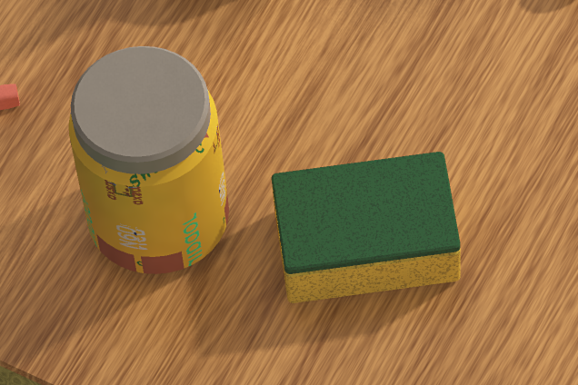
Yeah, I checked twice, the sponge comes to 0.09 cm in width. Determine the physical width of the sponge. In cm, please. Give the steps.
0.09 cm can't be right, so I'll go by the picture.
Distance: about 161.0 cm
Edges: (279, 238), (454, 215)
Size in pixels = sqrt((454 - 279)^2 + (238 - 215)^2) = 177 px
Focal length: about 3140 px
Actual size = distance * size in pixels / focal length = 161.0 * 177 / 3140 = 9.1 cm
